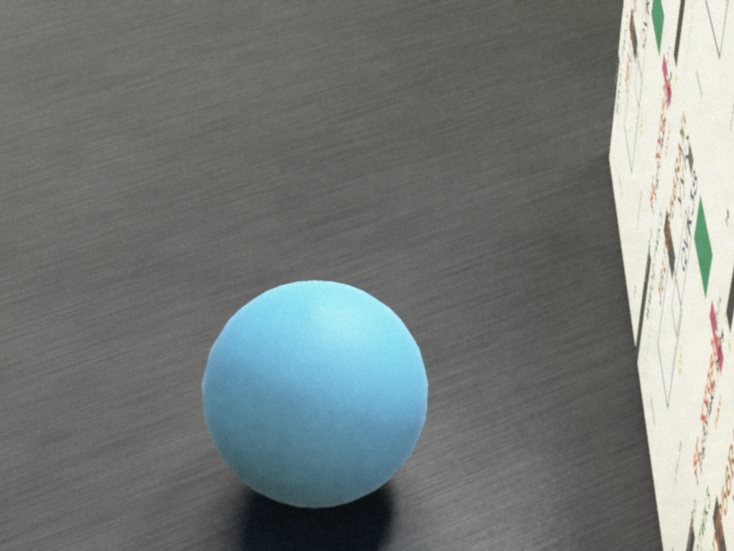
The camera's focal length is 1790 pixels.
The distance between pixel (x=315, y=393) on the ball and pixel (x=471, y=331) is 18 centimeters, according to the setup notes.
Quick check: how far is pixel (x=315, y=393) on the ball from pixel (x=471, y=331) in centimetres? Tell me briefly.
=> It comes to 18 centimeters.
